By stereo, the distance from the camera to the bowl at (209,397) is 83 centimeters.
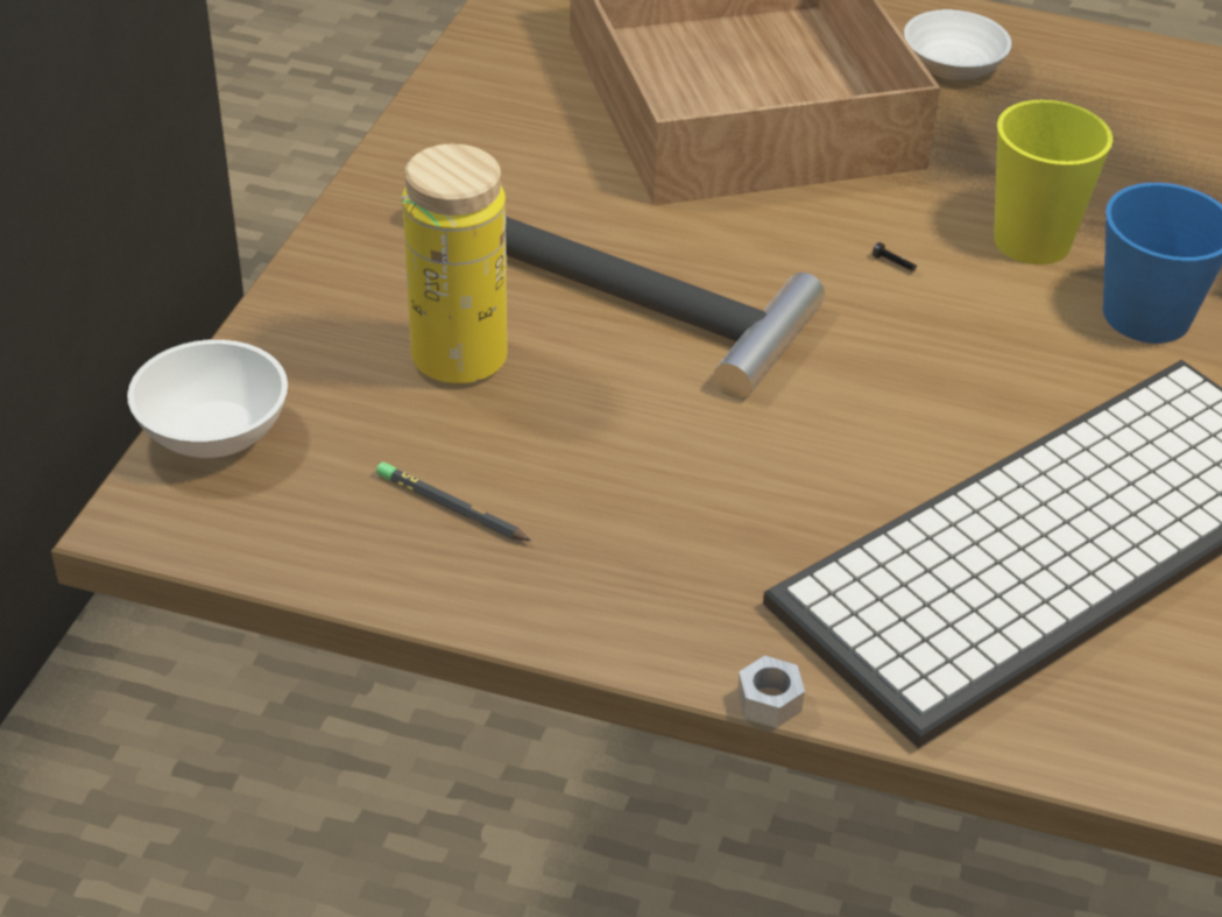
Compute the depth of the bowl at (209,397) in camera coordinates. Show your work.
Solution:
Distance from the camera ≈ 83.0 cm (your figure)
Answer: 83.0 cm
